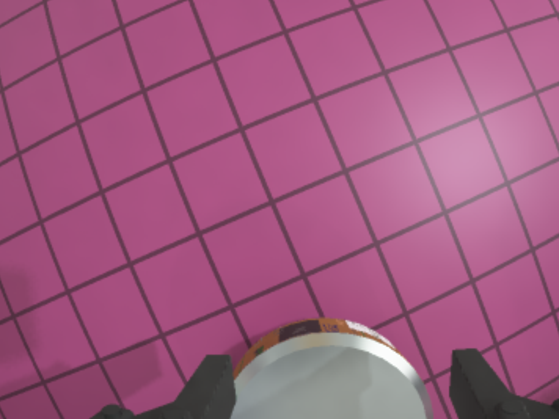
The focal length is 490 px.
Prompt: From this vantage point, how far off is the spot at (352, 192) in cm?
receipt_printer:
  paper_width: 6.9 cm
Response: 20.7 cm.

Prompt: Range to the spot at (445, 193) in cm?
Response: 20.7 cm.

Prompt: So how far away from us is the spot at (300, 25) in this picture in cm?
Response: 20.9 cm.

